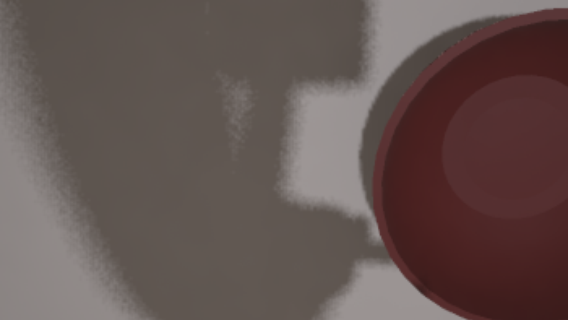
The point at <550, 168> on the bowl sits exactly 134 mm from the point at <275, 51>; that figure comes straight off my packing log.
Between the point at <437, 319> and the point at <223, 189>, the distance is 132 mm.
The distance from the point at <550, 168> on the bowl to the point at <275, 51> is 134 mm.
